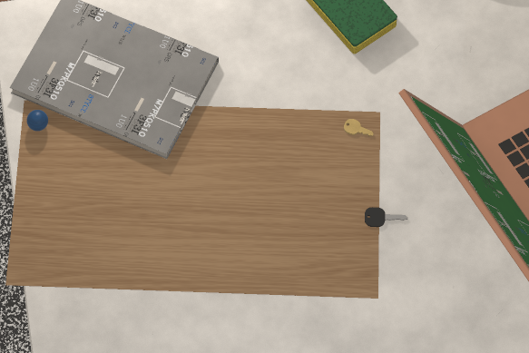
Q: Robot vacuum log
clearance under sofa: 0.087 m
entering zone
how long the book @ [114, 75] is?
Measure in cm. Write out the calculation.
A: Depth ≈ 262.8 cm
Edges: (37, 42), (193, 108)
Size in the image = √((193 - 37)² + (108 - 42)²) = 169 px
Focal length ≈ 2110 px
Real size = depth × size in the image / focal length = 262.8 × 169 / 2110 = 21.0 cm
